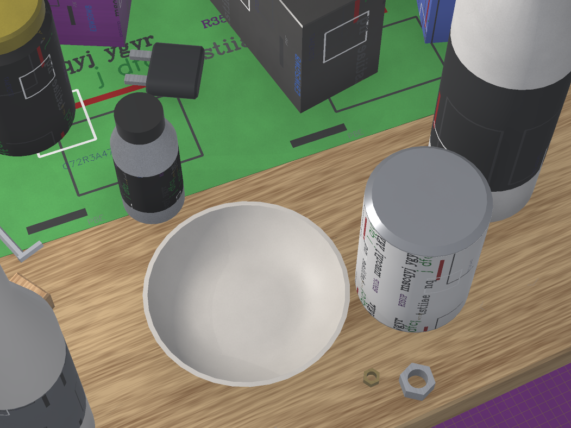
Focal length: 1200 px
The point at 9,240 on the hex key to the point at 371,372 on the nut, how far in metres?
Approx. 0.252 m.

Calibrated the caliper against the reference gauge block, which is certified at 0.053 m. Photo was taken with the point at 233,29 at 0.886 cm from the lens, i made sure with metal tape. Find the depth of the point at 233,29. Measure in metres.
That 0.886 cm doesn't fit this picture. I'd estimate 0.886 m.

